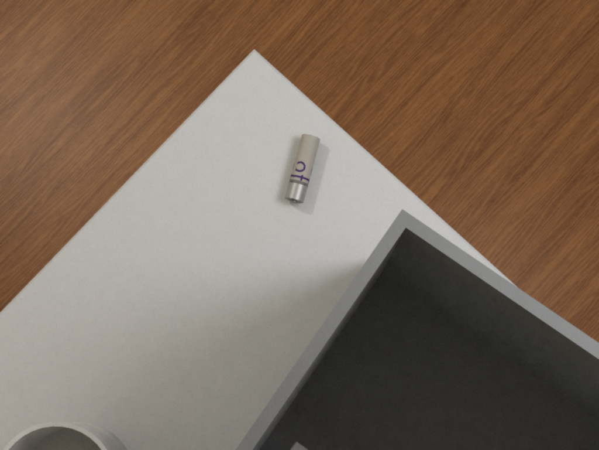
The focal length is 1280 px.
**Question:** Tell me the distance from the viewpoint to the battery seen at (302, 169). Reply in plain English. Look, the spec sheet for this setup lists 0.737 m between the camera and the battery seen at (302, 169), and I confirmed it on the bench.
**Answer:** It's 0.737 m.

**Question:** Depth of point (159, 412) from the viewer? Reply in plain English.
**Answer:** The camera is 0.727 m from point (159, 412).

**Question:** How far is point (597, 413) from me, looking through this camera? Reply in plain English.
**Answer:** That's 0.704 m.

